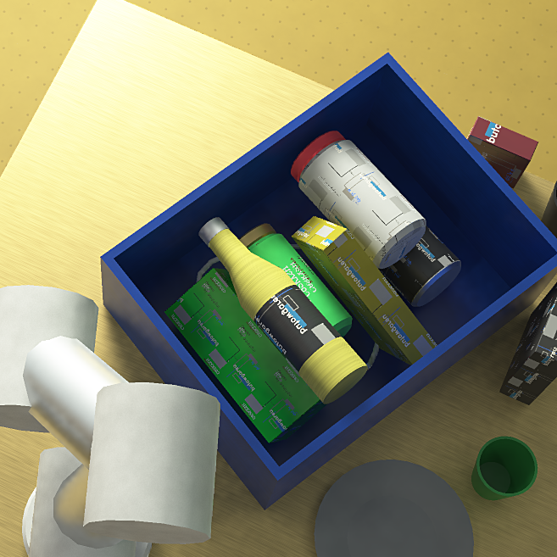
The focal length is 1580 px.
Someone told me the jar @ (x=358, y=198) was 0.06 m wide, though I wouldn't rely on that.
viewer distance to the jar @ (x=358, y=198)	1.72 m
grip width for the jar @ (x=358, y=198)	0.08 m
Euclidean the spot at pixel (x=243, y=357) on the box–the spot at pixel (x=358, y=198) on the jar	0.21 m
